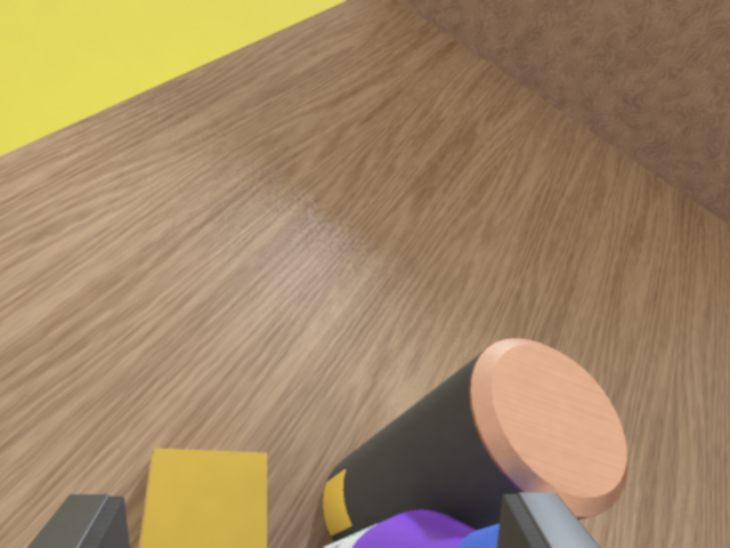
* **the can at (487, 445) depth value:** 13.8 cm.
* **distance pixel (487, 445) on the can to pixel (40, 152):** 29.7 cm.
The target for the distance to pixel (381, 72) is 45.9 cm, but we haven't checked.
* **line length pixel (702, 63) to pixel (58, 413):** 62.6 cm.
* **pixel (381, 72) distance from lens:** 50 cm.
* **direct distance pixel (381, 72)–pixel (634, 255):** 29.5 cm.
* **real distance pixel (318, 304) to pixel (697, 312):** 36.1 cm.
